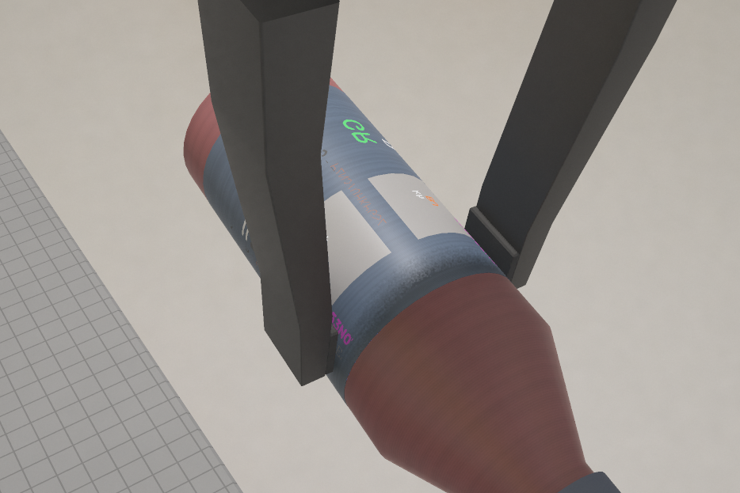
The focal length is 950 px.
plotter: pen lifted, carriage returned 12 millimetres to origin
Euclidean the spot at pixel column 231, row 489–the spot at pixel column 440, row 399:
232 millimetres
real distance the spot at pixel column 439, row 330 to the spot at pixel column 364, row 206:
45 millimetres
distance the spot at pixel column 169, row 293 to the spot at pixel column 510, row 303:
1725 millimetres
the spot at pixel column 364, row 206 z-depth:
264 millimetres
